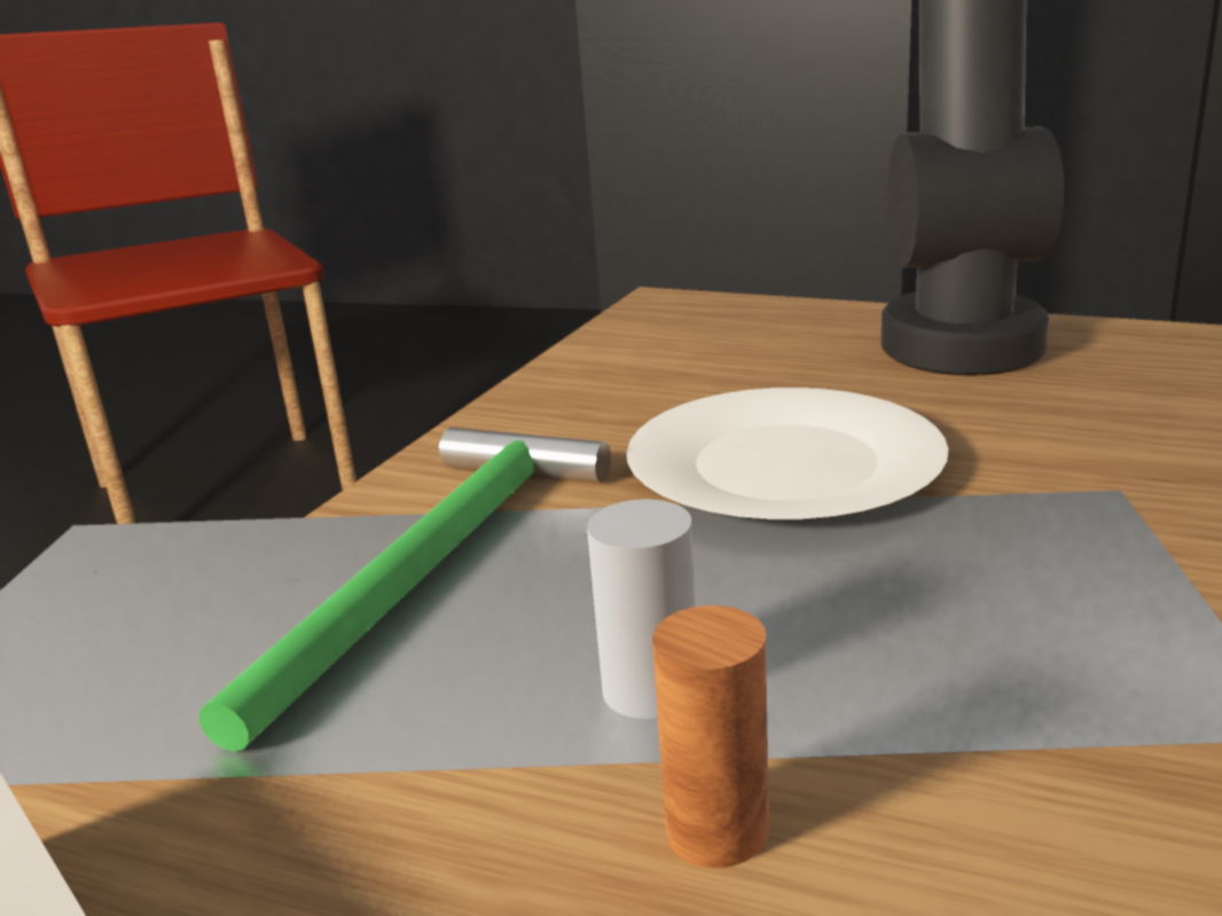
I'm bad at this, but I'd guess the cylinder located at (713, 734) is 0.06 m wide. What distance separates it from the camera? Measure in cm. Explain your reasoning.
Actual span ~ 3.8 cm
Opposite edges: (660, 738), (767, 734)
Span in pixels = sqrt((767 - 660)**2 + (738 - 734)**2) = 107 px
Focal length ~ 1100 px
Depth = focal length * actual span / span in pixels = 1100 * 3.8 / 107 = 39.1 cm
